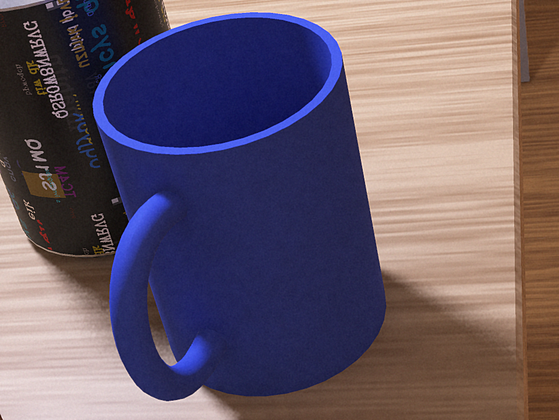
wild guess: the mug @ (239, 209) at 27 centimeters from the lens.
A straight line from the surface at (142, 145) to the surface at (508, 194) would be 15.7 centimeters long.
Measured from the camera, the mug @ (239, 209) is 34.5 centimeters away.
